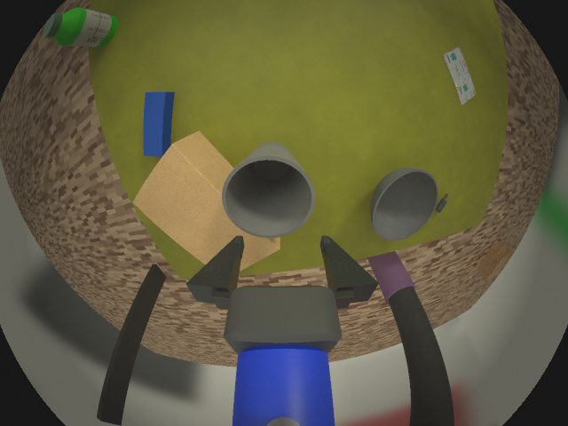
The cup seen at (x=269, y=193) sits 21.4 centimeters from the camera.
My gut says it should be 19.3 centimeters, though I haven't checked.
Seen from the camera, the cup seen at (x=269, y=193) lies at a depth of 21.4 centimeters.
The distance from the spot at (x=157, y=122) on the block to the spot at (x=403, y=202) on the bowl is 36.1 centimeters.
